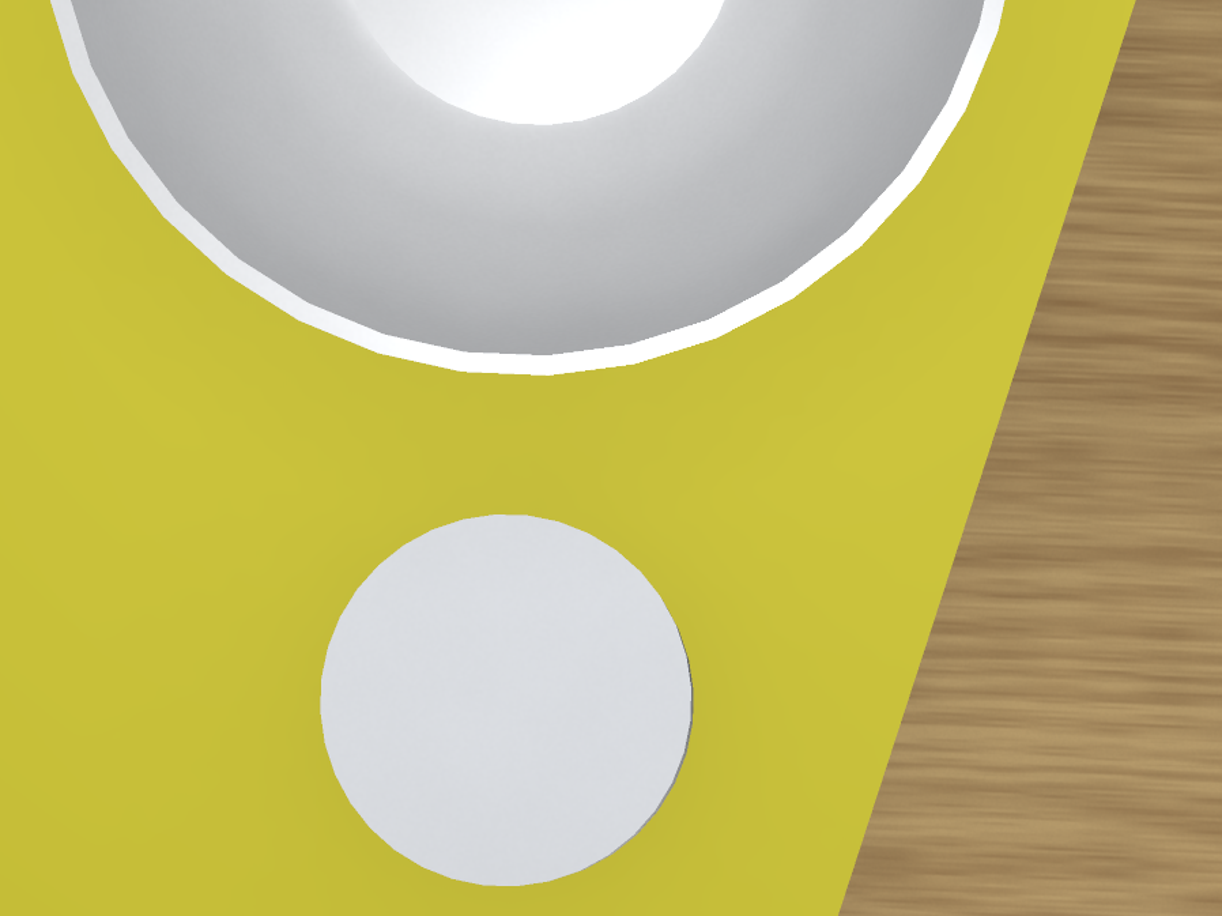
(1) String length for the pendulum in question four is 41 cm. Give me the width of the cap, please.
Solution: Close to 5.7 cm.
